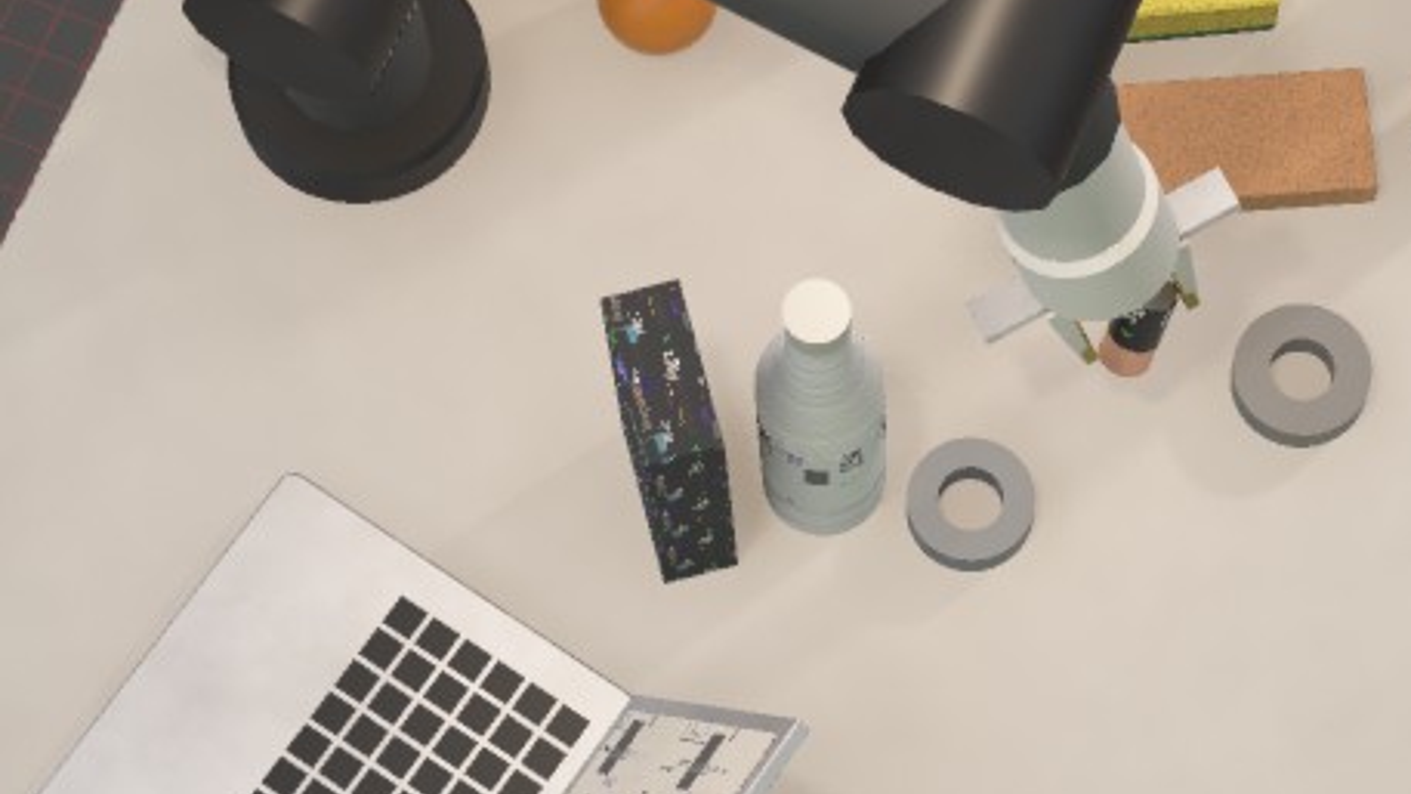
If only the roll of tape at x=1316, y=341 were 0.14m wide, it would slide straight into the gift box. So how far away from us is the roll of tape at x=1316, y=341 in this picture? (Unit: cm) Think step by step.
Real size ≈ 6.8 cm
Edge pixels: (1230, 375), (1369, 375)
Size in the image = 1369 - 1230 = 139 px
Focal length ≈ 4420 px
Depth = focal length * real size / size in the image = 4420 * 6.8 / 139 = 216.2 cm
